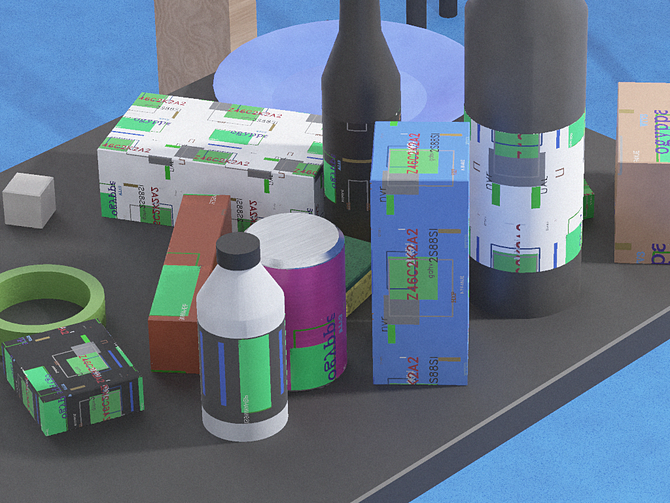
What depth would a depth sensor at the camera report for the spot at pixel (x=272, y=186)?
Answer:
2.22 m
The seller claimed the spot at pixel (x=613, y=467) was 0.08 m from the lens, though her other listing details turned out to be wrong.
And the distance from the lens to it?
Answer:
3.36 m
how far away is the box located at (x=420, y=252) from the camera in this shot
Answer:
2.01 m
